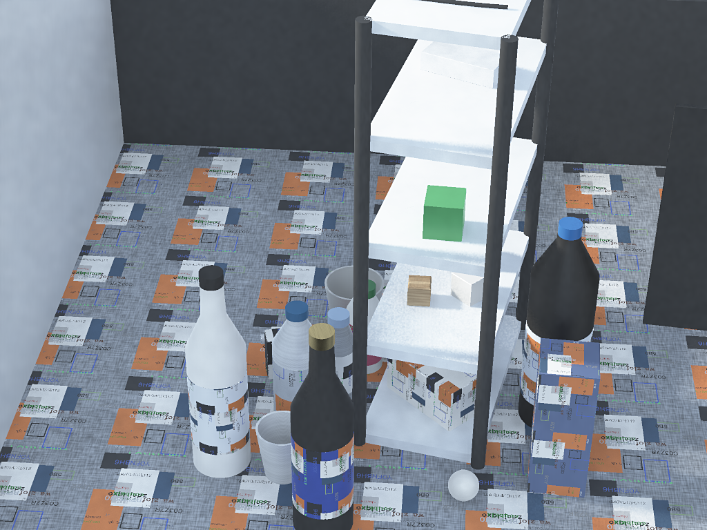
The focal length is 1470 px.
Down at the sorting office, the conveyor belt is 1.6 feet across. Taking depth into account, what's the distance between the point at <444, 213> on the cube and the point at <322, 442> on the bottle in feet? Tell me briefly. Around 1 foot.
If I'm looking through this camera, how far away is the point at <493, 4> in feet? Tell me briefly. Estimated at 5.4 feet.
